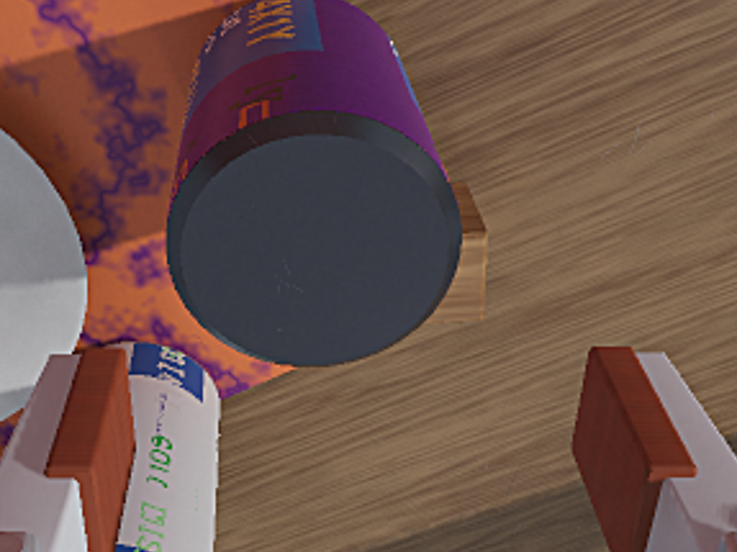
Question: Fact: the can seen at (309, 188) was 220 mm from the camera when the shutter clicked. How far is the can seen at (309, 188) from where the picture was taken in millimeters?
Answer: 220 mm

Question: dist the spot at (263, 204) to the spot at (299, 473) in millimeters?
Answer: 223 mm

